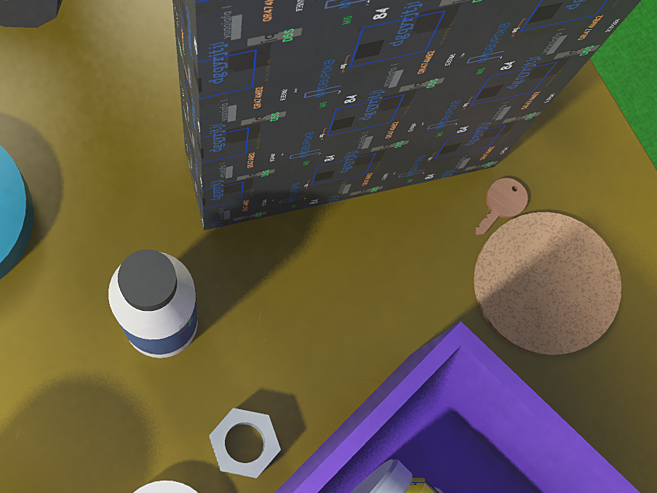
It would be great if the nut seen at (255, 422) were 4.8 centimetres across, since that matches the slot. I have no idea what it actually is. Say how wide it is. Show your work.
Depth ≈ 54.1 cm
Endpoints: (209, 436), (279, 450)
Size in pixels = √((279 − 209)² + (450 − 436)²) = 71 px
Focal length ≈ 890 px
Physical size = depth × size in pixels ÷ focal length = 54.1 × 71 ÷ 890 = 4.3 cm
